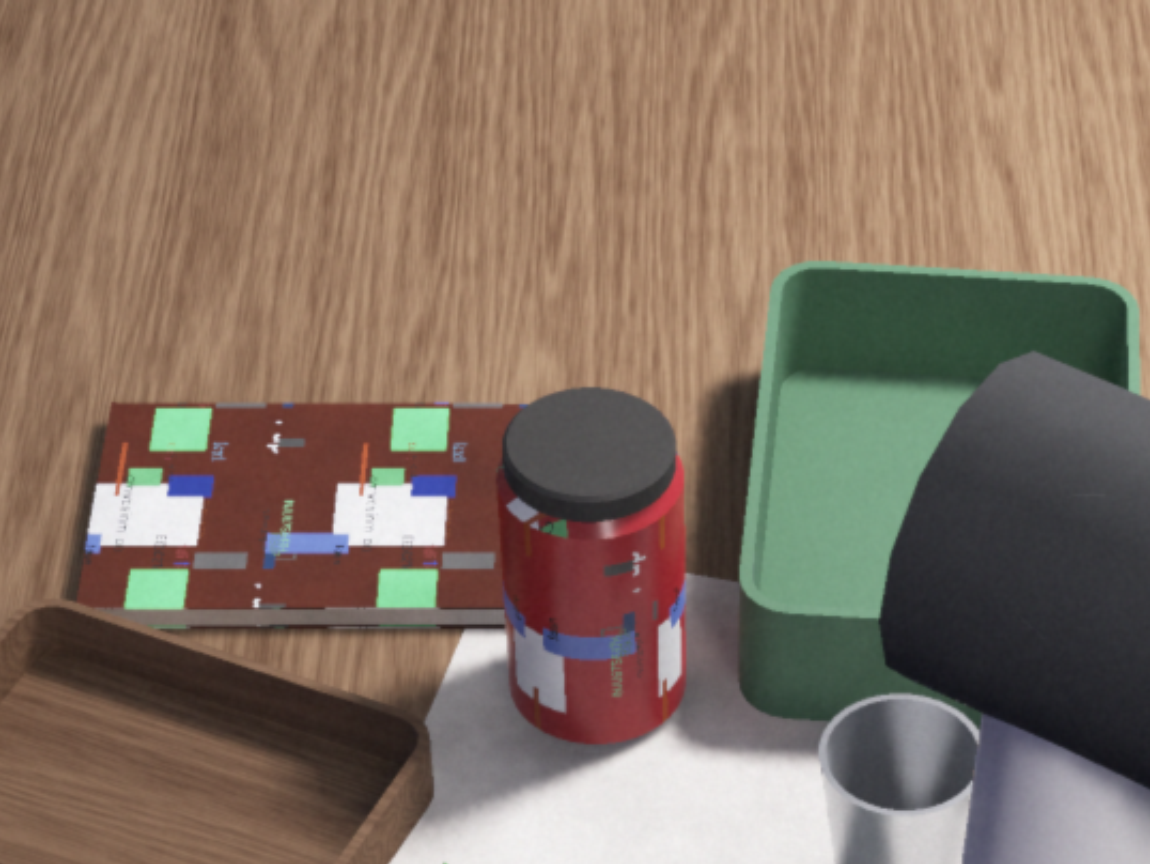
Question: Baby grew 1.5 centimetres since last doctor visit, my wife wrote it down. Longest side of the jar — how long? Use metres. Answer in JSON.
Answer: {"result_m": 0.16}

